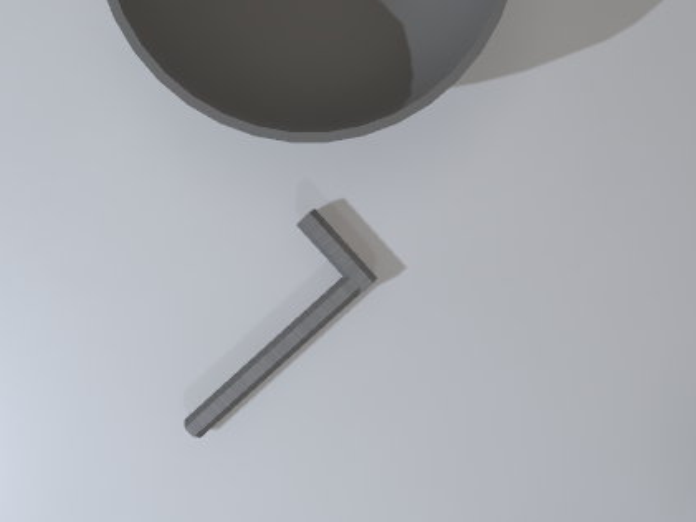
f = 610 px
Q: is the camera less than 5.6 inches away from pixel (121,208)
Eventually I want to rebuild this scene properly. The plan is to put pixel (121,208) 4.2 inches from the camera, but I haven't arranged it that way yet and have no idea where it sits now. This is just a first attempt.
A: no
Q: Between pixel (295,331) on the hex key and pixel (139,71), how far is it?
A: about 4.3 inches
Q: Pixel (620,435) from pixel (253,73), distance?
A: about 7.5 inches
